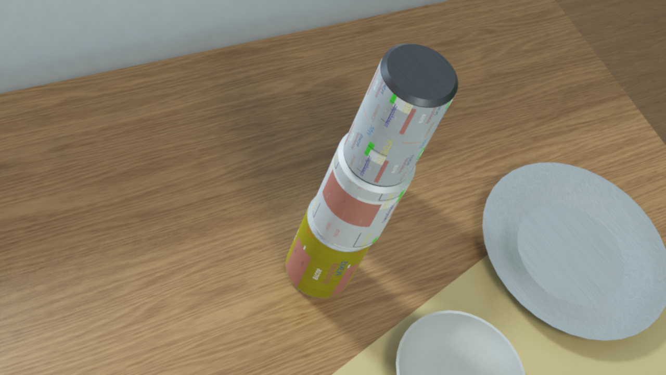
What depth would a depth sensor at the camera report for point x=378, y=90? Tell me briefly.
Depth: 73.9 centimetres.
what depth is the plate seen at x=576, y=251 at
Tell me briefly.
It's about 111.3 centimetres away.
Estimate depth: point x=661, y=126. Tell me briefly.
It's about 252.1 centimetres away.
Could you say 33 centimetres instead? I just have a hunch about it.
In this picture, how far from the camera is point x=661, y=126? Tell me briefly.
Maybe 252.1 centimetres.
